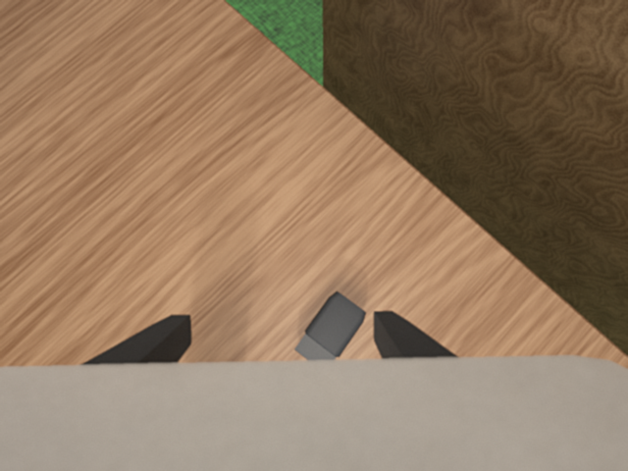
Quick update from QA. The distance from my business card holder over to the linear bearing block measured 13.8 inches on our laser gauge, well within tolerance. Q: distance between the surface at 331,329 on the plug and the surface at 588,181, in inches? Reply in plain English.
Just about 21.5 inches.

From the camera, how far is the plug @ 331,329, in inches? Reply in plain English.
Estimated at 9 inches.

